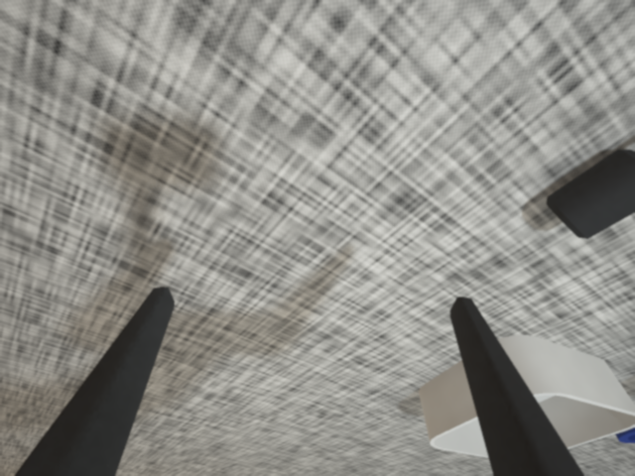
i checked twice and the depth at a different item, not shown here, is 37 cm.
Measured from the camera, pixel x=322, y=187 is 18.4 cm away.
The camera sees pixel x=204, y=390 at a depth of 35.9 cm.
